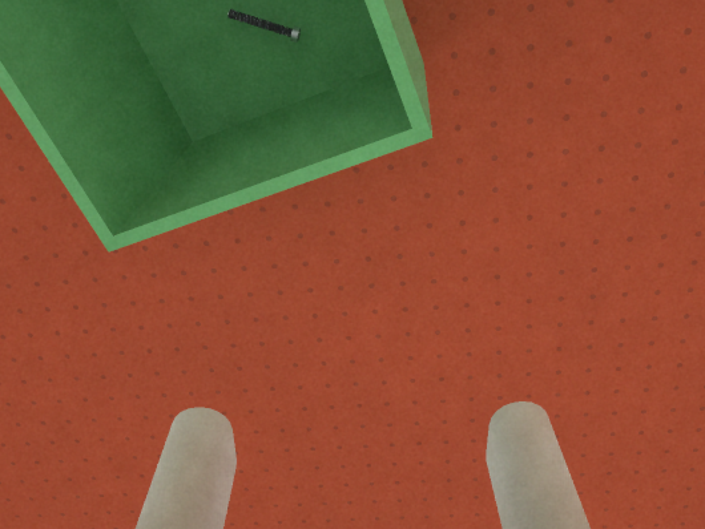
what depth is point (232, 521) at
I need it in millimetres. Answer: 325 mm
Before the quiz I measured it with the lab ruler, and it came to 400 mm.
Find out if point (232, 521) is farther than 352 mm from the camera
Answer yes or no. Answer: yes
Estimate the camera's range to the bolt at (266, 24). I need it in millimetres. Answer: 245 mm
